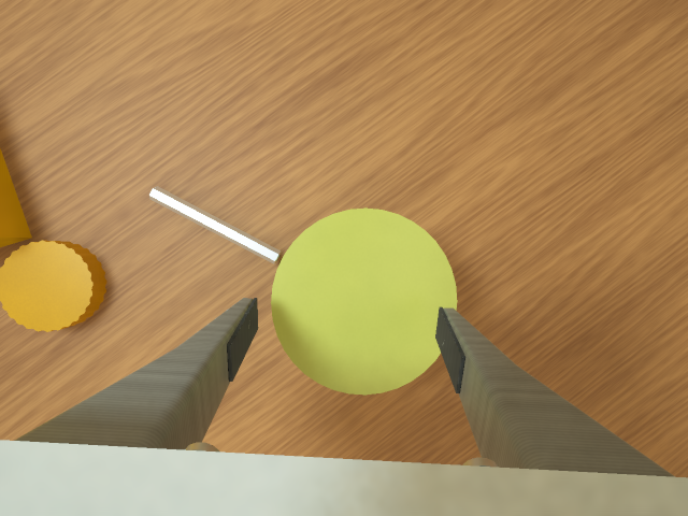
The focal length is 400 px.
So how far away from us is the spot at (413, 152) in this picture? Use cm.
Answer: 19.9
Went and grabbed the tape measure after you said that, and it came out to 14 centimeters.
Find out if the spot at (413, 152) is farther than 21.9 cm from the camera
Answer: No.
